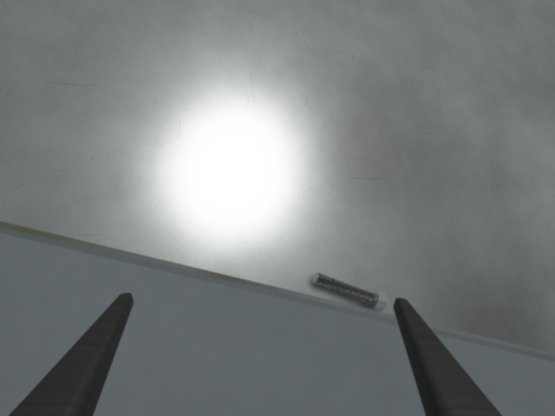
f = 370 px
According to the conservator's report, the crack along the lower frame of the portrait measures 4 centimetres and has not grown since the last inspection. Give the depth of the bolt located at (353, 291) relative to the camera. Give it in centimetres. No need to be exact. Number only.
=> 19
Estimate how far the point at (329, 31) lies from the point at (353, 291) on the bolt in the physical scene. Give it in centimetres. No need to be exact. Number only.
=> 17
